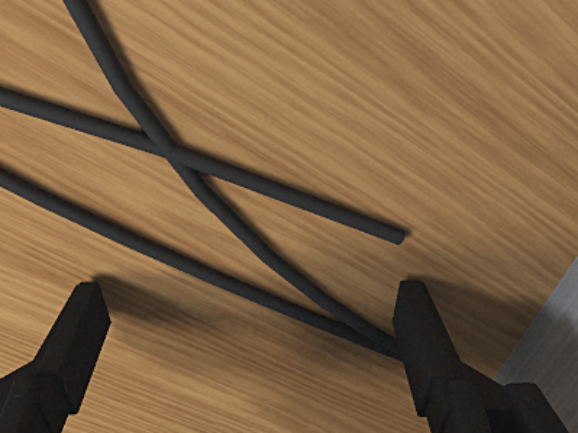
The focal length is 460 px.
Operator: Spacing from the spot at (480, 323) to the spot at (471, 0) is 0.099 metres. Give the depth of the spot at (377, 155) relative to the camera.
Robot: 0.115 metres
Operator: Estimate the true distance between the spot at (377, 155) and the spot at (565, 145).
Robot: 0.044 metres
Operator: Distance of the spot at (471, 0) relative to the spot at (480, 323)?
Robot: 0.099 metres
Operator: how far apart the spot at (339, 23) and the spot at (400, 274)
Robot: 0.074 metres
